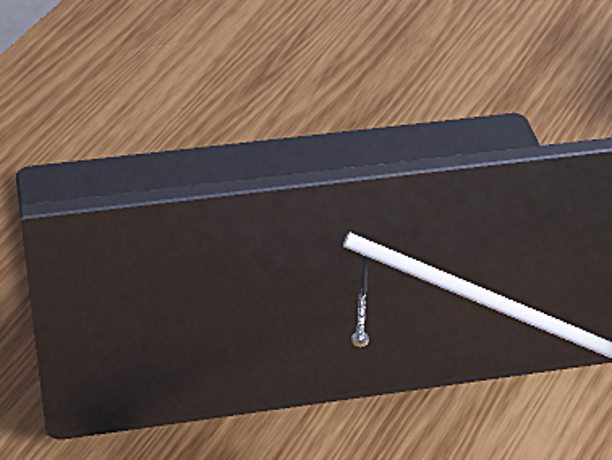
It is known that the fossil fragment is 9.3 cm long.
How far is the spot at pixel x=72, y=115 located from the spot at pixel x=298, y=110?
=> It's about 15.3 cm.
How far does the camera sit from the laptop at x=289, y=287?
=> 88.9 cm or so.
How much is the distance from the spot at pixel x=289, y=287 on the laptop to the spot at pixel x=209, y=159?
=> Just about 27.5 cm.
